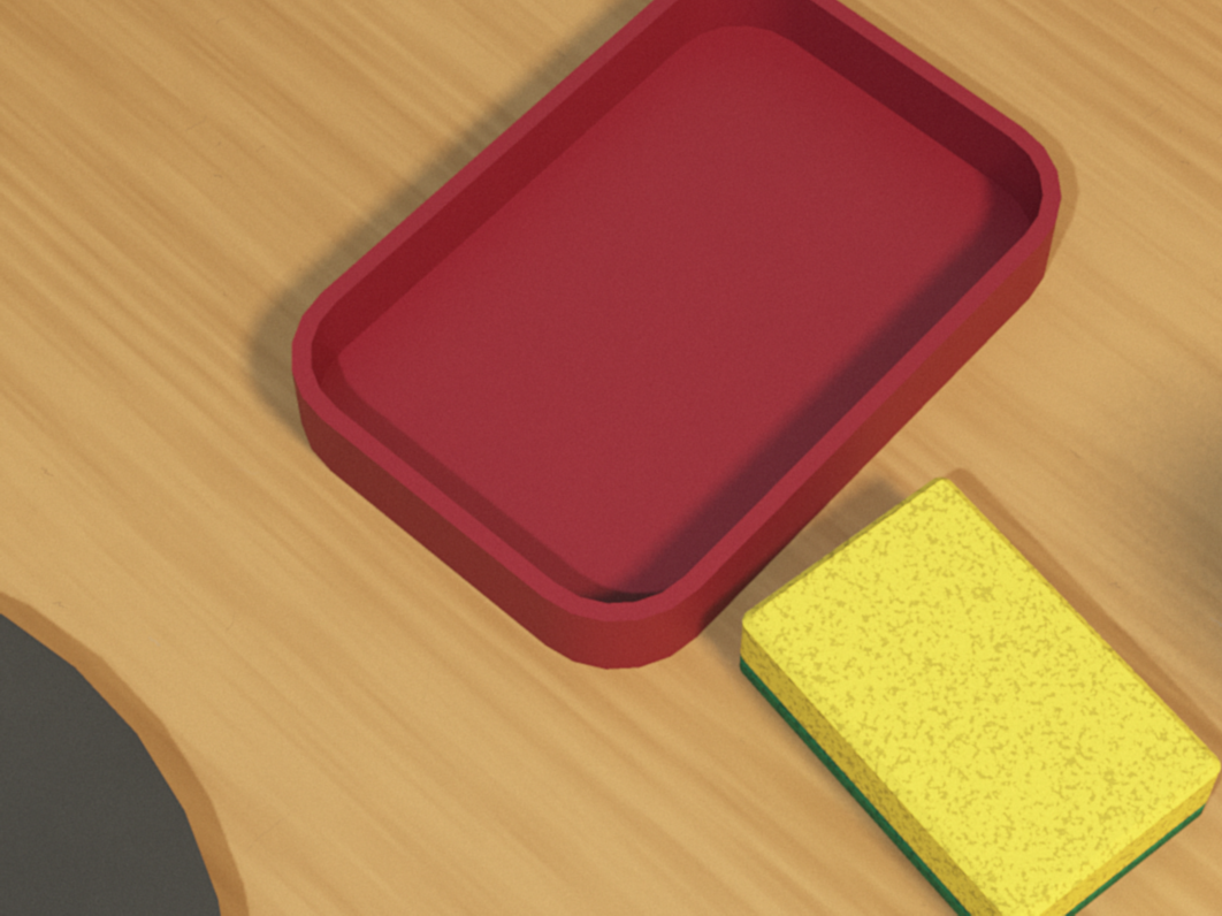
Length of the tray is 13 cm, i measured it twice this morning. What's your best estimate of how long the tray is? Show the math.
True span ≈ 13.0 cm (your figure)
There's nothing to calculate: the length is 13.0 cm.
